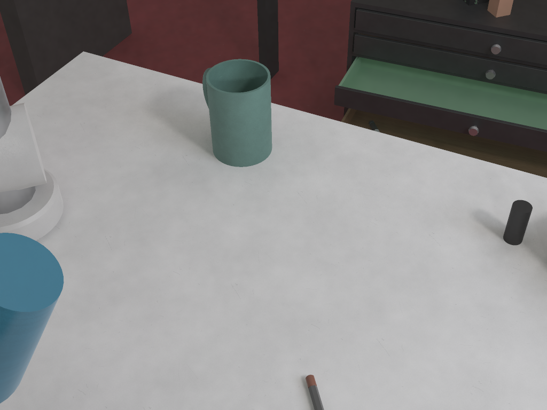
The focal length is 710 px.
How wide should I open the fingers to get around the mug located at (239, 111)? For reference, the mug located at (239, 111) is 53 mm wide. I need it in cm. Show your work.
True span = 5.3 cm (from the question)
There's nothing to calculate: the width is 5.3 cm.
